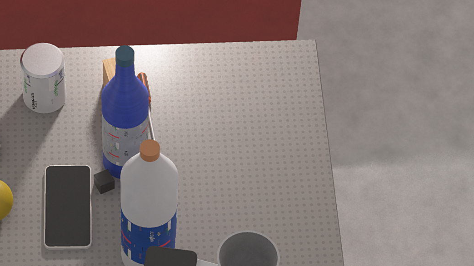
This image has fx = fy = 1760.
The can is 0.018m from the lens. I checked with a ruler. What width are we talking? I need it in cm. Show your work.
0.018m can't be right, so I'll go by the picture.
Depth ≈ 293.7 cm
Opposite edges: (21, 79), (65, 76)
Span in pixels = √((65 - 21)² + (79 - 76)²) = 44 px
Real span = depth · span in pixels / focal length = 293.7 · 44 / 1760 = 7.3 cm
